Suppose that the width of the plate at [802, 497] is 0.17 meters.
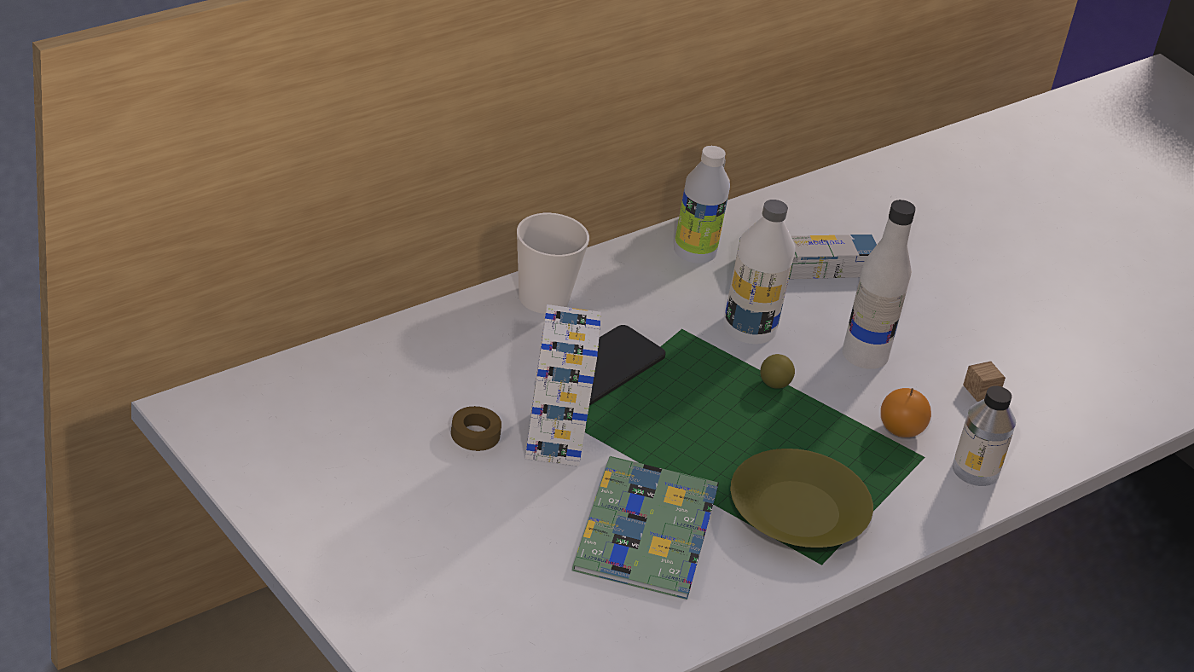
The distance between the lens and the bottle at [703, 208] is 3.01 meters.
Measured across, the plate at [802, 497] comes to 0.17 meters.
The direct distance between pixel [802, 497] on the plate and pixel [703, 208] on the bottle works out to 0.48 meters.
